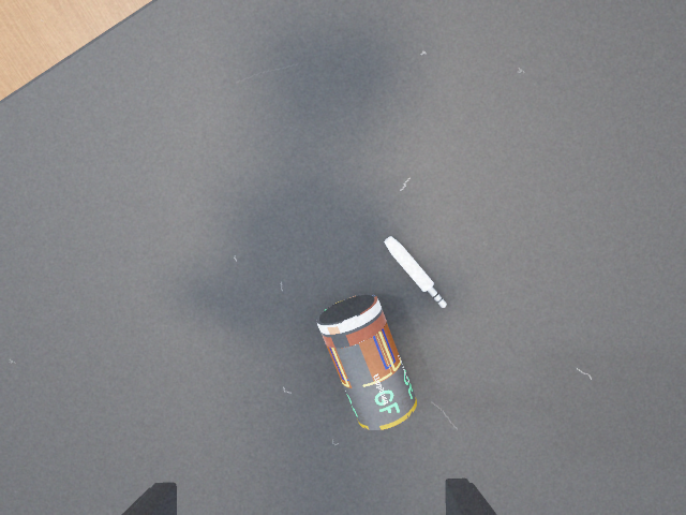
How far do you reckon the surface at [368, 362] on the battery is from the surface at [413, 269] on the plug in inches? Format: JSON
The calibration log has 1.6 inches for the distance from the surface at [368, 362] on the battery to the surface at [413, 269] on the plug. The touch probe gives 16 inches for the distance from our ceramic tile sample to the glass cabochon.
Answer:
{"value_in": 1.6}
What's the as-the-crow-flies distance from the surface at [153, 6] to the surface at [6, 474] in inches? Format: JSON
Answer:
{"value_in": 8.5}
